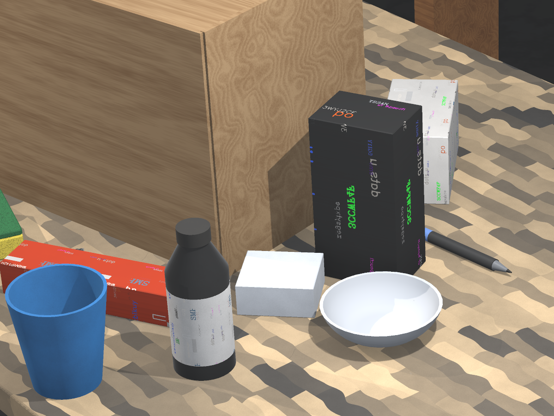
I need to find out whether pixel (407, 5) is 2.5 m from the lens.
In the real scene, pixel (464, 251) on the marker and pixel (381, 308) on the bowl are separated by 0.12 m, point to point.
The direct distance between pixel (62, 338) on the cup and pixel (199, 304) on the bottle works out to 0.12 m.
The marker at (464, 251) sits 1.9 m from the camera.
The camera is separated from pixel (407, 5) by 4.75 m.
